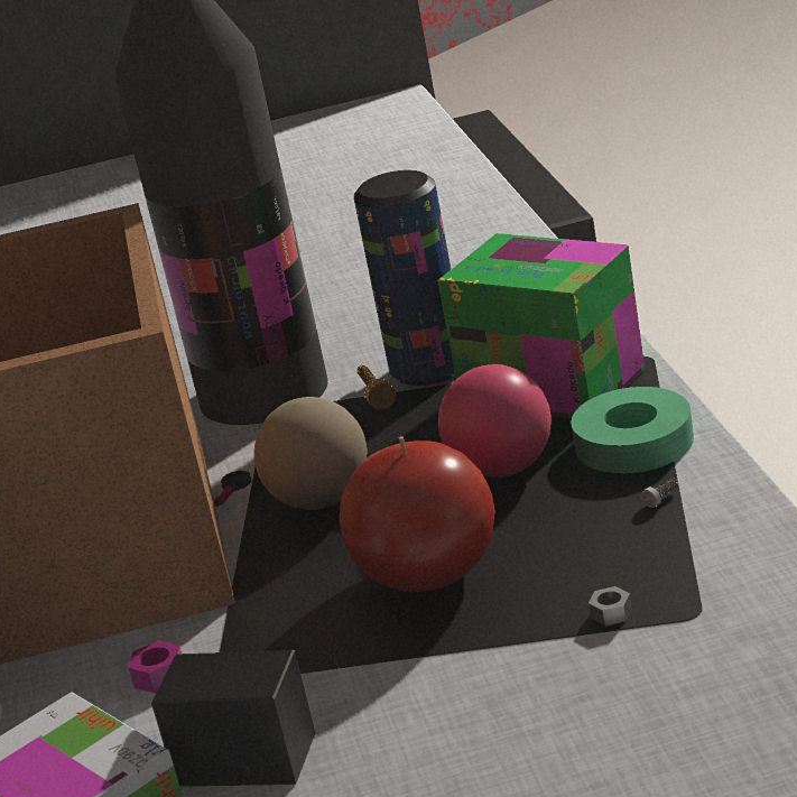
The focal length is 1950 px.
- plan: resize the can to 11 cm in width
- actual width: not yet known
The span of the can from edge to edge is 5 cm.
